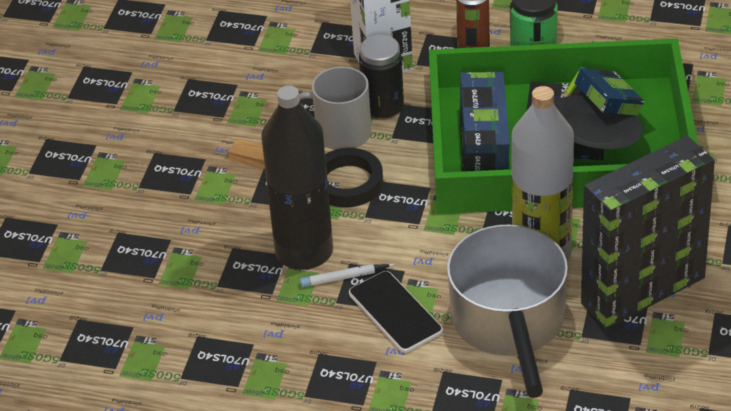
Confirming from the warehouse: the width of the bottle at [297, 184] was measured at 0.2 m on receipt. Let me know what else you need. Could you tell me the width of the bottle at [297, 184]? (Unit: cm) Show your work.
Actual size = 20.0 cm, as given
No estimate is needed, so the answer is 20.0 cm.
